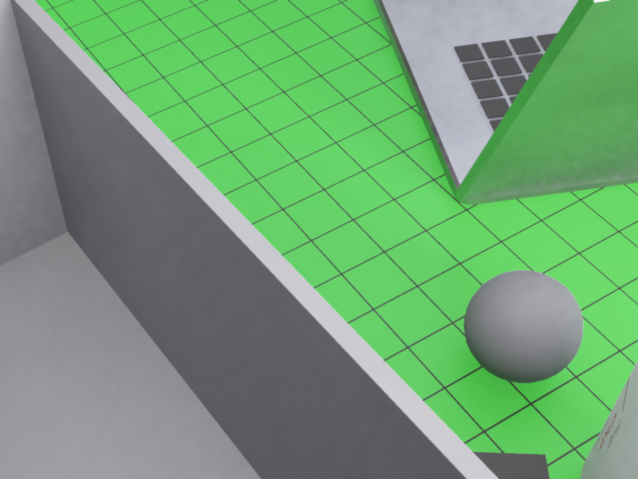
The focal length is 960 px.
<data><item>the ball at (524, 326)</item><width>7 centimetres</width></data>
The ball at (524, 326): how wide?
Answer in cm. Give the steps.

True span ~ 7.0 cm (as stated)
There's nothing to calculate: the width is 7.0 cm.
